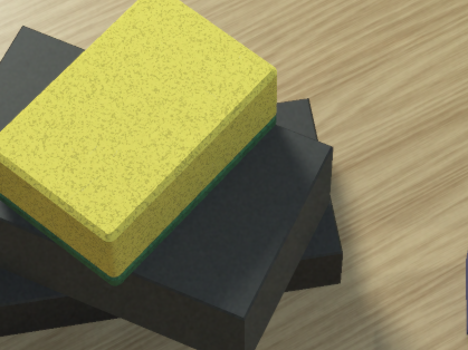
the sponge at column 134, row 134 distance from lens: 704 mm.
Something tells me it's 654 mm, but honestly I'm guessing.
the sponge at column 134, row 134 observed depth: 704 mm.
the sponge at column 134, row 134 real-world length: 98 mm.
